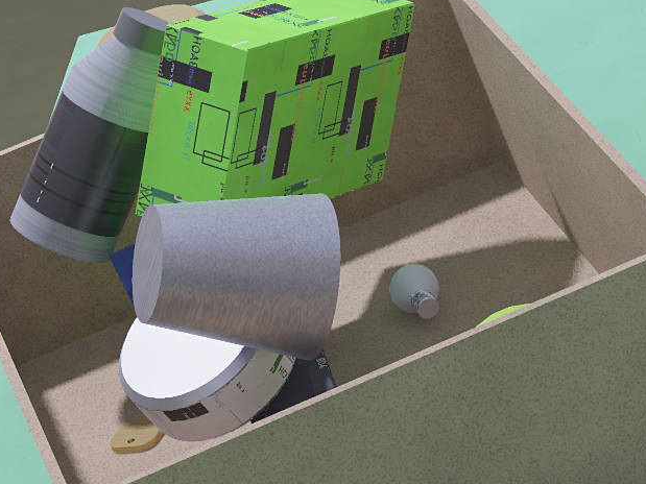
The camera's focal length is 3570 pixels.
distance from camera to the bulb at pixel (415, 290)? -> 1.82 meters.
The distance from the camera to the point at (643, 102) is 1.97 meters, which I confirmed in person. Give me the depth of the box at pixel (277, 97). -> 1.73 meters.
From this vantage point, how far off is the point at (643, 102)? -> 1.97 meters.
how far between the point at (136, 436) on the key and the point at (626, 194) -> 0.31 meters.
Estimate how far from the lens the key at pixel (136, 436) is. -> 1.81 meters.
